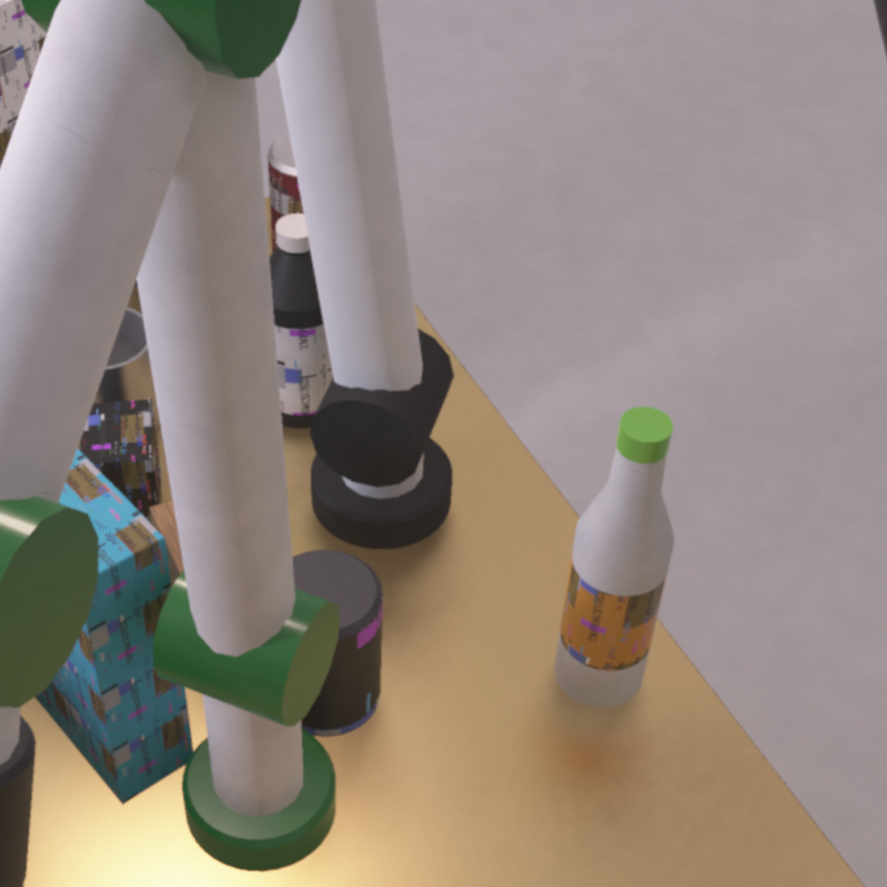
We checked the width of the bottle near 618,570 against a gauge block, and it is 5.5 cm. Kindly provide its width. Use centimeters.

According to the information above, 5.5 cm.

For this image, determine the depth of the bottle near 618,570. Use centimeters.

87.7 cm.

